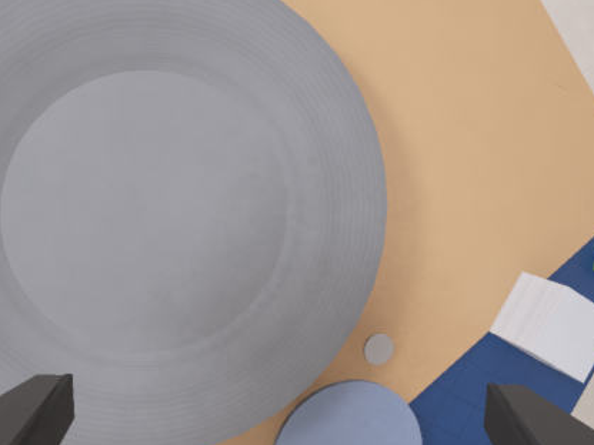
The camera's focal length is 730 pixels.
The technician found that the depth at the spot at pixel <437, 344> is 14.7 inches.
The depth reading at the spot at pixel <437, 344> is 14.7 inches.
